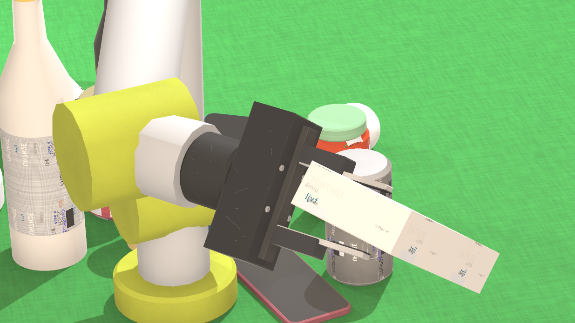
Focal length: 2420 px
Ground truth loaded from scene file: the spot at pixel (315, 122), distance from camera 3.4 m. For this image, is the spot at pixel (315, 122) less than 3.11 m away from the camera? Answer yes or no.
No.
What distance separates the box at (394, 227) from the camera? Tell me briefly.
The camera is 2.44 m from the box at (394, 227).
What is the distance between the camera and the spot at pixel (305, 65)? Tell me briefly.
3.92 m.
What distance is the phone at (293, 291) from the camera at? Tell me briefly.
The depth is 3.27 m.
